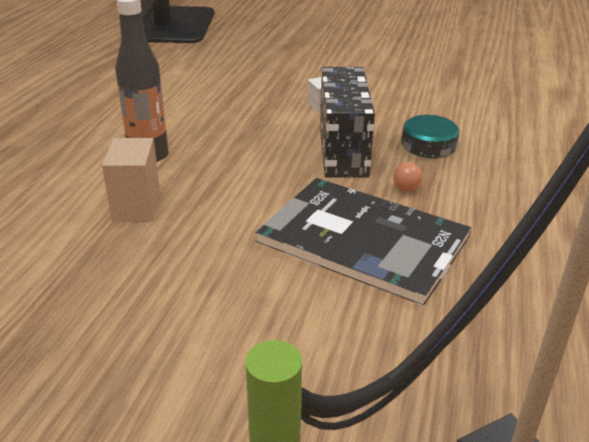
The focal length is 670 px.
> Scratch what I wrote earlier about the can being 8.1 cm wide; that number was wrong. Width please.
8.3 cm
